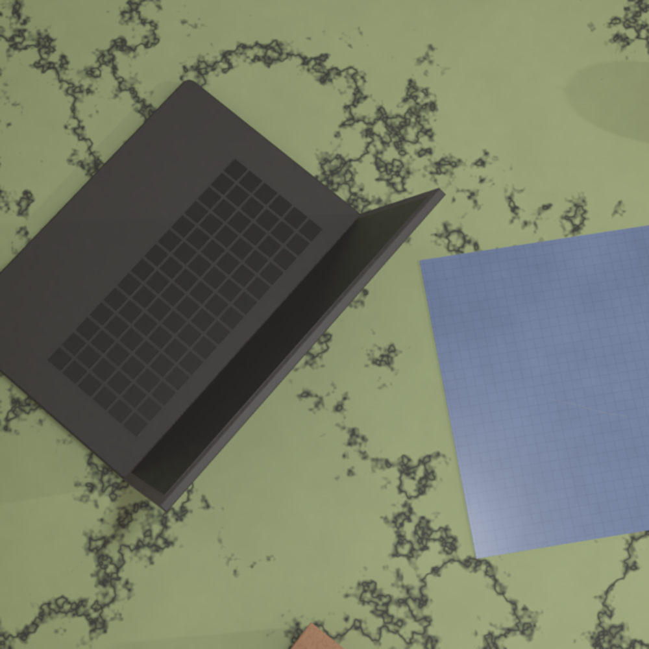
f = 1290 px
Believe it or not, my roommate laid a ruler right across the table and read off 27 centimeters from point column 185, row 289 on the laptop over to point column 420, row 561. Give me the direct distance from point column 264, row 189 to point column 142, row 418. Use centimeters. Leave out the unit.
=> 20.2
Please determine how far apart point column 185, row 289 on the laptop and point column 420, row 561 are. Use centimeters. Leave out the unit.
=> 27
